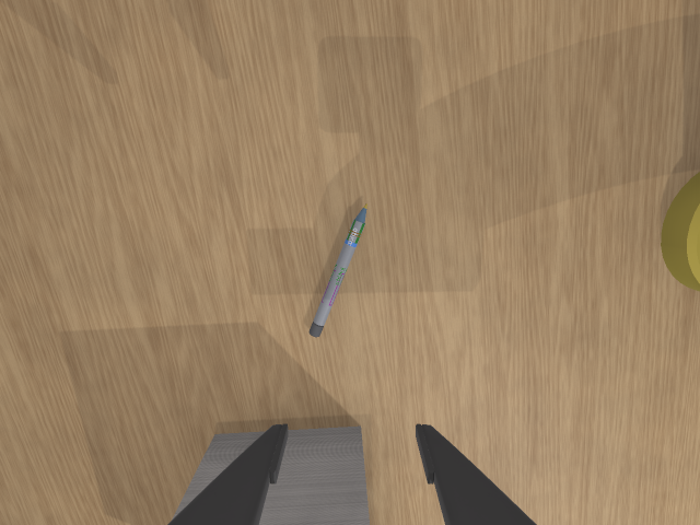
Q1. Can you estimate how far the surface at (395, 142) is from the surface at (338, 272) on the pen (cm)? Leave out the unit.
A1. 8.6

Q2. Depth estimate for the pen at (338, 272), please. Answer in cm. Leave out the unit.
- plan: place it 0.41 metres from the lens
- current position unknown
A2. 21.1

